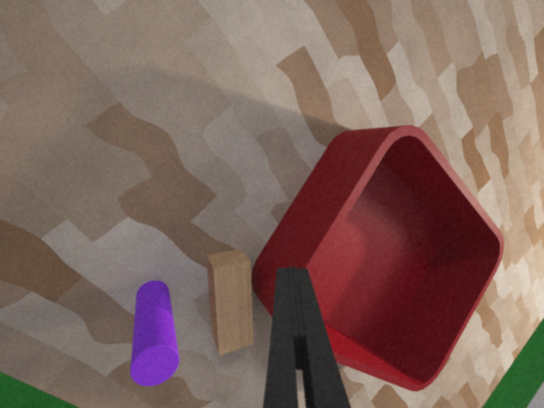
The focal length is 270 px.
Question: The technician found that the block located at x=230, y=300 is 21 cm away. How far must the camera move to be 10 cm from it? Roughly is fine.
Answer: 11 cm

